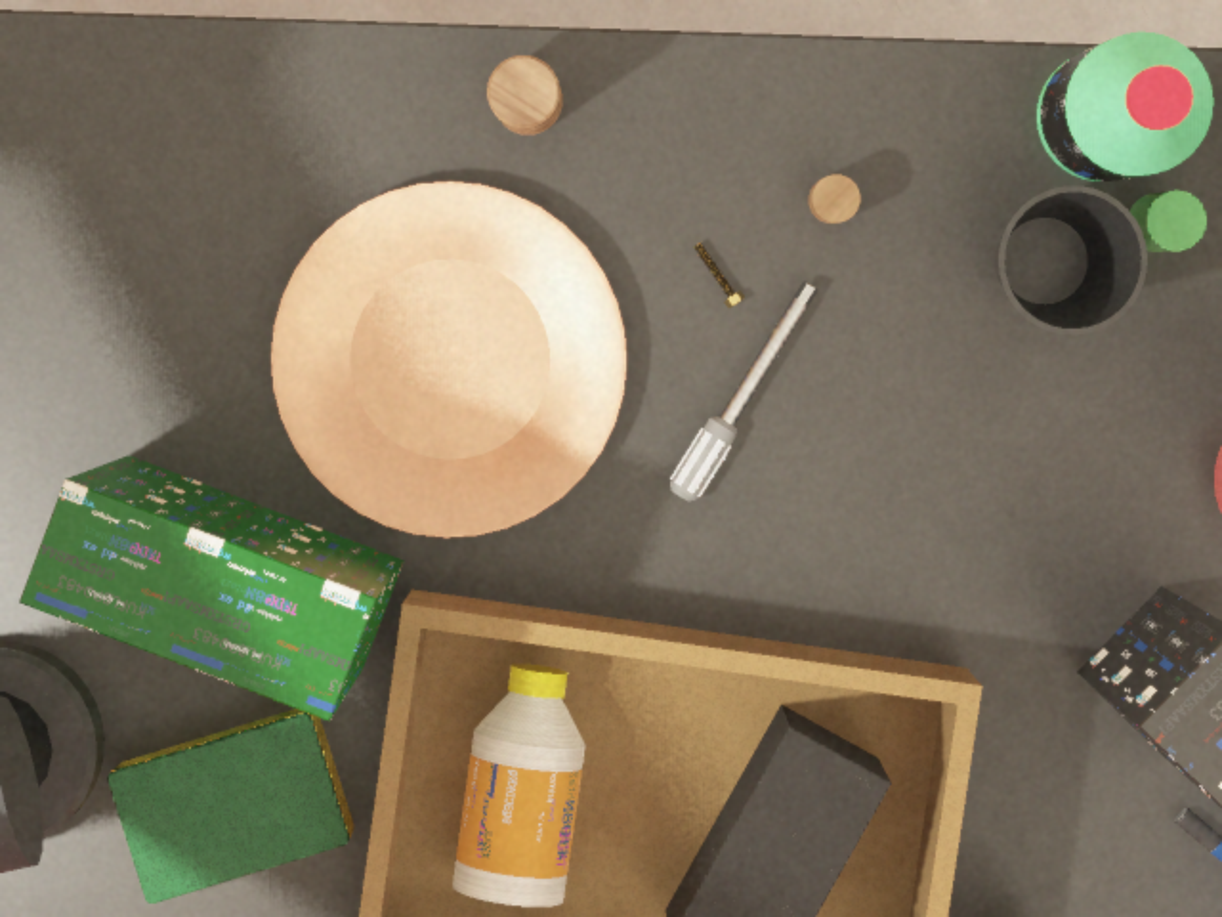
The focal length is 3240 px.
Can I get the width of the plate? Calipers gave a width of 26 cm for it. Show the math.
Actual size = 26.0 cm (your figure)
Answer: 26.0 cm
